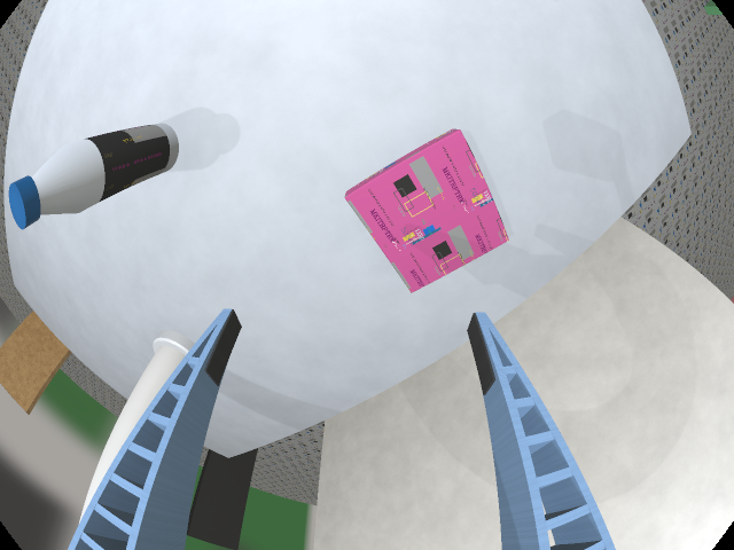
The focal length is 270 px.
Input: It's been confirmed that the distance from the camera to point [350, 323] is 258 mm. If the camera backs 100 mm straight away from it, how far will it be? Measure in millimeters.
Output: 358
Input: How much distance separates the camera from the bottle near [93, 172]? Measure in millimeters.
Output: 89
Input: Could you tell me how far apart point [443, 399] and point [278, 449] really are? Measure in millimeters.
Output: 1839
